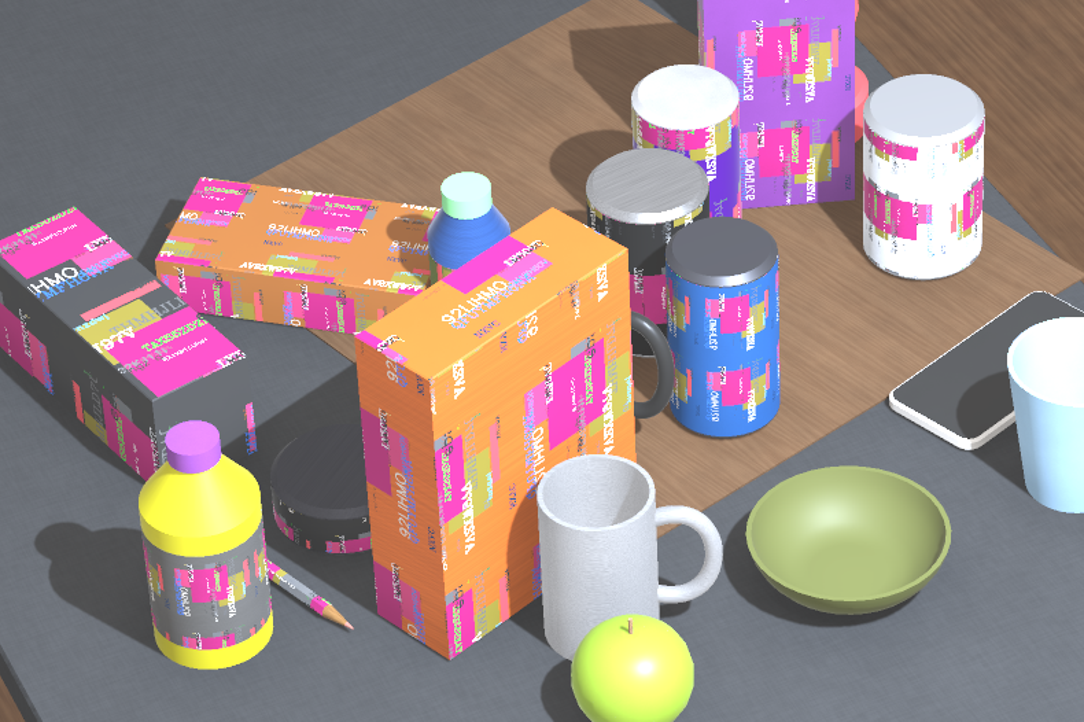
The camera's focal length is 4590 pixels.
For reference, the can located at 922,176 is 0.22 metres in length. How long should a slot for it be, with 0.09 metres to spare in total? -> 0.31 metres
